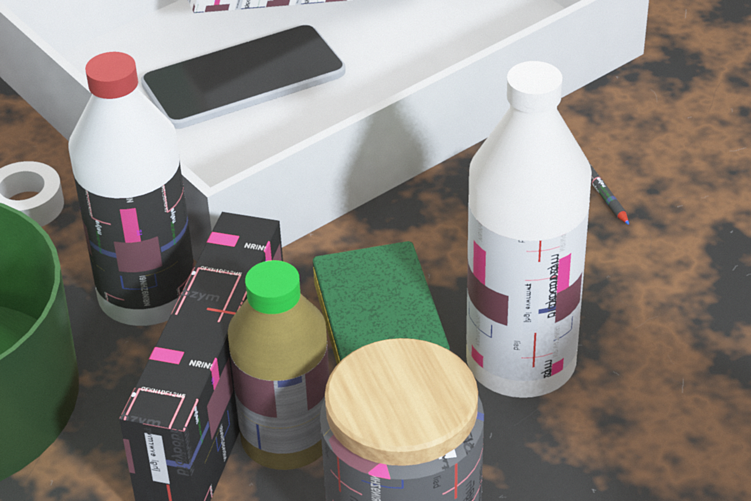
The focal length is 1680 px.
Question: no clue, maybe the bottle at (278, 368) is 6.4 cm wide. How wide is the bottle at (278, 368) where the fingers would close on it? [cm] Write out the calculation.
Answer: Distance ≈ 96.4 cm
Endpoints: (231, 368), (328, 361)
Size in pixels = √((328 − 231)² + (368 − 361)²) = 97 px
Actual size = distance × size in pixels ÷ focal length = 96.4 × 97 ÷ 1680 = 5.6 cm
